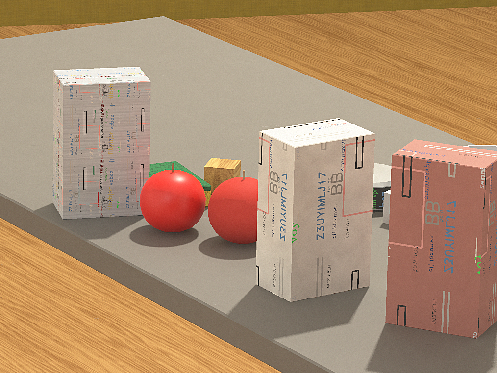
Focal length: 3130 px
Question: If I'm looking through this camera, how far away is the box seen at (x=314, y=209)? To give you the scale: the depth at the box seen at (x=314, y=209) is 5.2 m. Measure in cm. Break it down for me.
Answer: Depth = 520.0 cm (from the question)
There's nothing to calculate: the depth is 520.0 cm.
